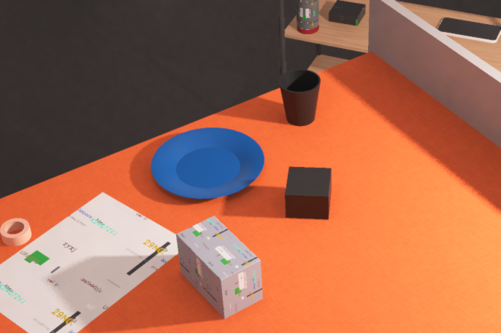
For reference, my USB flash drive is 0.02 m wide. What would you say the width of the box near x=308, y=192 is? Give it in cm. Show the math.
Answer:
Distance ≈ 175.0 cm
Endpoints: (285, 192), (330, 193)
Apparent size = √((330 - 285)² + (193 - 192)²) = 45 px
Focal length ≈ 1080 px
Actual size = distance × apparent size / focal length = 175.0 × 45 / 1080 = 7.3 cm
